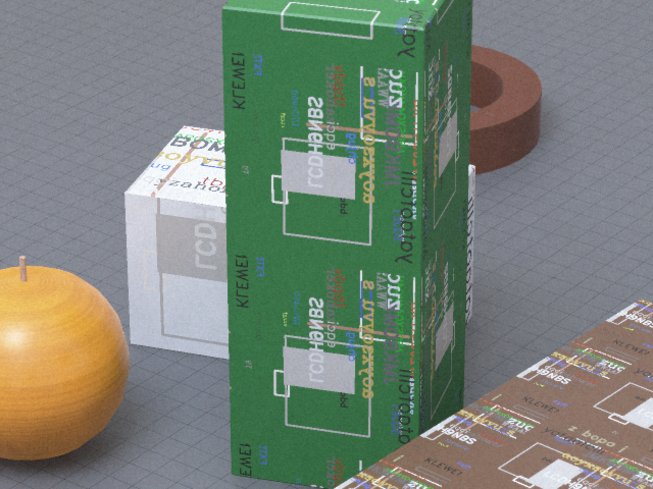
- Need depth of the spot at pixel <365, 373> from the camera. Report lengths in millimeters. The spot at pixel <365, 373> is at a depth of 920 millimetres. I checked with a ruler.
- That's 920 millimetres.
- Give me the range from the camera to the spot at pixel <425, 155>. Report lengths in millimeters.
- It's 884 millimetres away.
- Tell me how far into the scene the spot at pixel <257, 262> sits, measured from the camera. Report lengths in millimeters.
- 913 millimetres from the camera.
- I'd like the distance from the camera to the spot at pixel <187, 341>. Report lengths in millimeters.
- Depth: 1024 millimetres.
